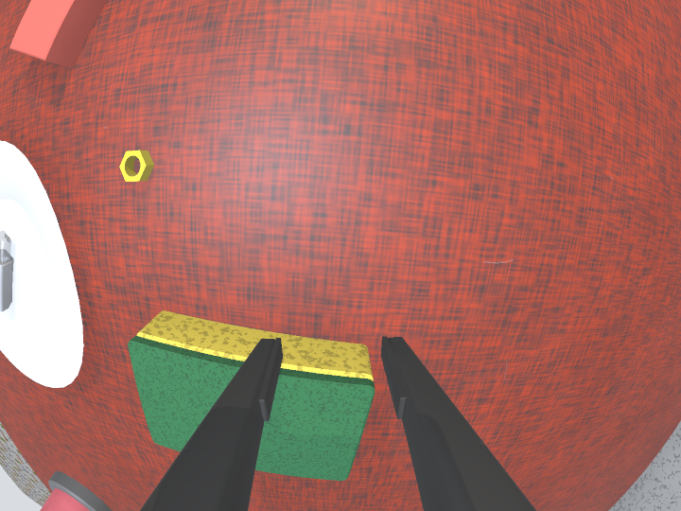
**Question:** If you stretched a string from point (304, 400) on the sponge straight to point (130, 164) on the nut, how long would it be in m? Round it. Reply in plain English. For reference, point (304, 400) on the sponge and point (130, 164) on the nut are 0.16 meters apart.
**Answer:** I'll go with the given 0.16 meters.

